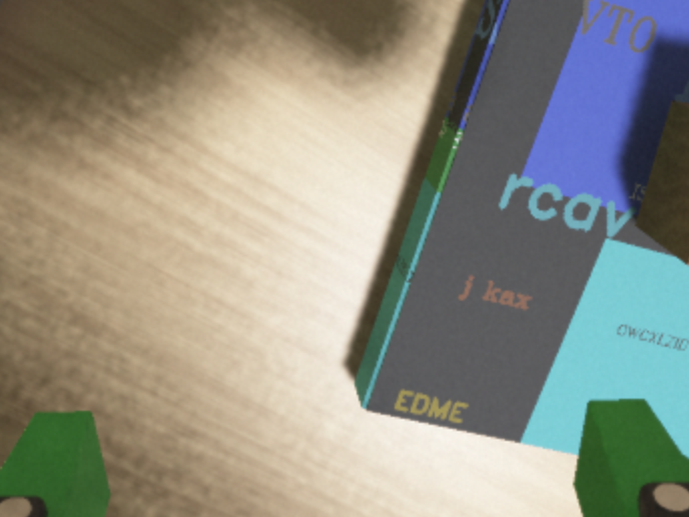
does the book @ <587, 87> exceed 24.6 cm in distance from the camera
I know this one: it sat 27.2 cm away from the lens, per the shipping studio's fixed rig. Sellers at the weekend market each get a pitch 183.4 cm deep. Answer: yes
